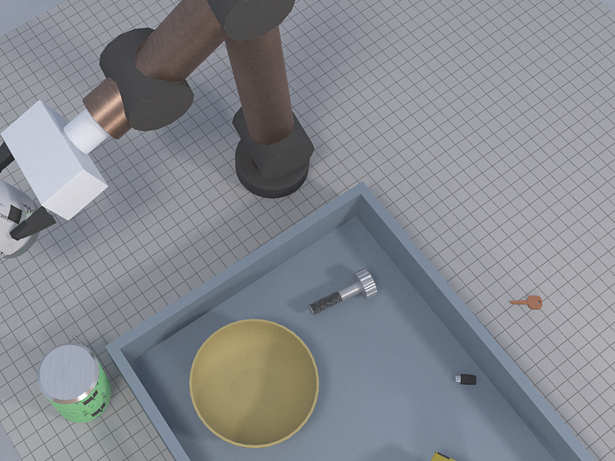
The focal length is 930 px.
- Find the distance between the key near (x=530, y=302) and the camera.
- 123.8 centimeters, roughly.
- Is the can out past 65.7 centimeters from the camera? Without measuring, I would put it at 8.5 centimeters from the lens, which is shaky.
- yes
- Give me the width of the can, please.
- Close to 7 centimeters.
